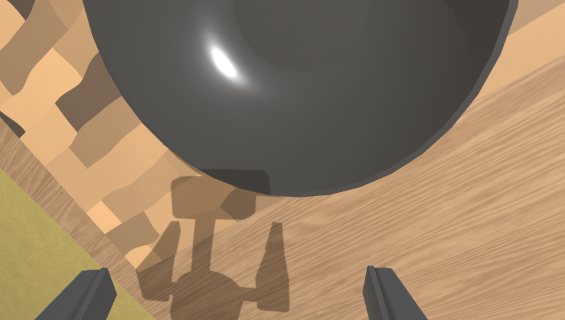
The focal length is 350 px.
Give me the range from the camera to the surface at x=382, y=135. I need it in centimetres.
18.4 centimeters
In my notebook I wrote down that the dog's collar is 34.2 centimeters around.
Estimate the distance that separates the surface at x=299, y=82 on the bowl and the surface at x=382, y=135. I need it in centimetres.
6.4 centimeters
